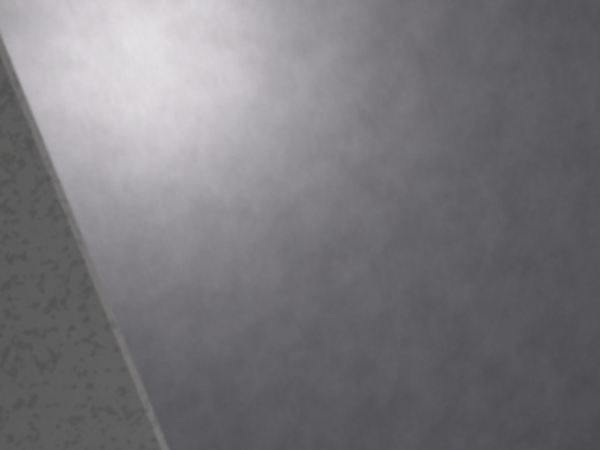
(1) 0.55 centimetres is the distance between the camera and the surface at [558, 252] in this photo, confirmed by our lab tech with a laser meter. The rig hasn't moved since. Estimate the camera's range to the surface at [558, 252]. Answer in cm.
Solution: 0.55 centimetres can't be right. It looks like about 151.5 centimetres.
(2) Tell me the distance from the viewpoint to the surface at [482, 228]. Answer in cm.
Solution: 141.9 centimetres.
